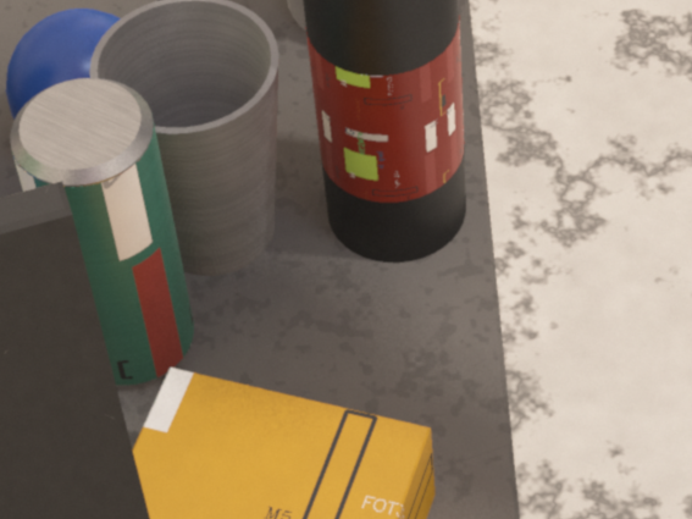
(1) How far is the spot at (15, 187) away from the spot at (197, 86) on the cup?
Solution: 105 mm
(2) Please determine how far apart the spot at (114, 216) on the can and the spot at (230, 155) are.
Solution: 70 mm
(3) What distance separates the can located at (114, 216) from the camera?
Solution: 818 mm
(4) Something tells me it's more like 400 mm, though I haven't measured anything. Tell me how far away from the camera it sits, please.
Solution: 818 mm
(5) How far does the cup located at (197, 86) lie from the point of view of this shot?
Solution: 926 mm
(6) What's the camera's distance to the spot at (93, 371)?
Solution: 410 mm
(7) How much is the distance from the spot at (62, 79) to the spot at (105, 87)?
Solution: 112 mm
